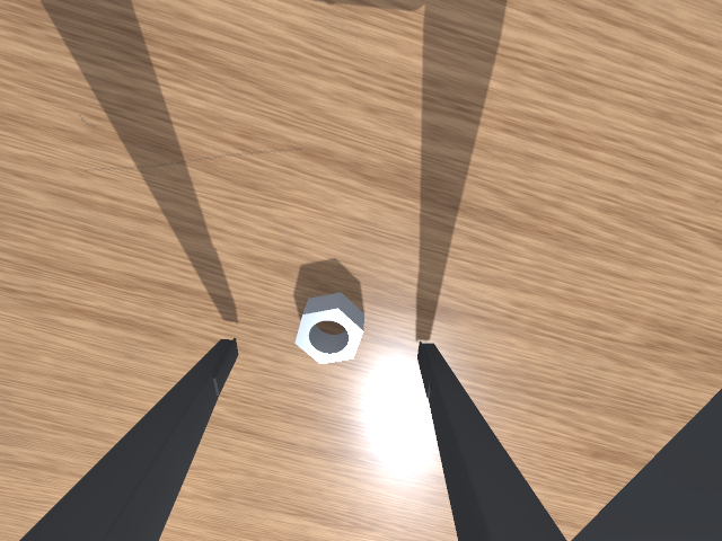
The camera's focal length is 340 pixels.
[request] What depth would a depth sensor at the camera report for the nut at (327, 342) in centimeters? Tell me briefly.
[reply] The nut at (327, 342) has a depth from the camera of 15 cm.
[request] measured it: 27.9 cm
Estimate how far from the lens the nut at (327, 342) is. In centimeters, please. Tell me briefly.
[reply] Along the camera's viewing axis, the nut at (327, 342) is 27.9 cm out.
